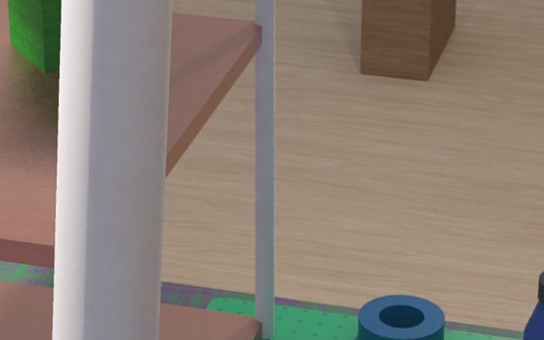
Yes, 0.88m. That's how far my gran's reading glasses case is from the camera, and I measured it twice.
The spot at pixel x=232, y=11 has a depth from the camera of 4.4m.
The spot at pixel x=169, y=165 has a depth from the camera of 1.11m.
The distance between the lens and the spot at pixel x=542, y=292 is 1.19m.
